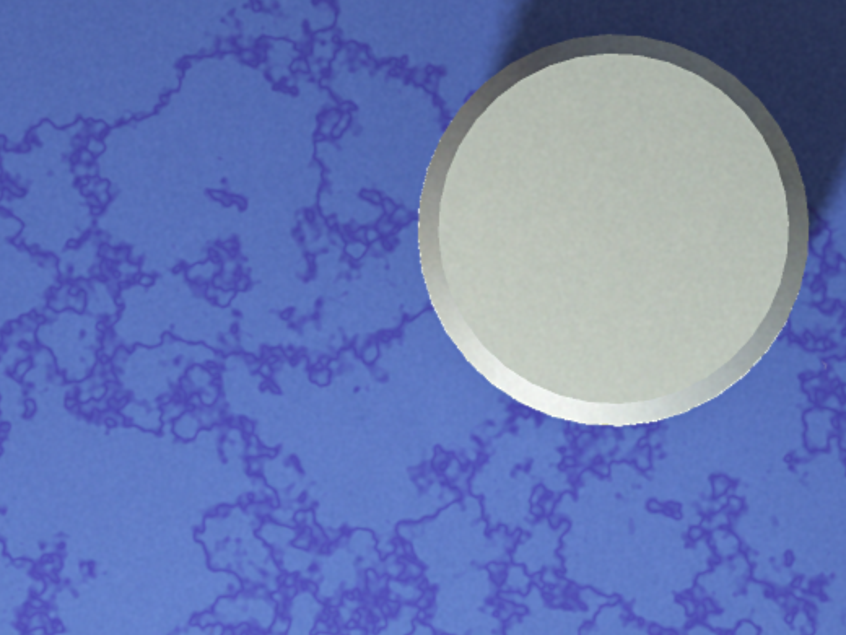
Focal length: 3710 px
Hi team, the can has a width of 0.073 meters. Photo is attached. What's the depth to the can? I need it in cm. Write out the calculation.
Actual size = 7.3 cm (as stated)
Endpoints: (418, 229), (807, 229)
Apparent size = 807 - 418 = 389 px
Depth = focal length * actual size / apparent size = 3710 * 7.3 / 389 = 69.6 cm
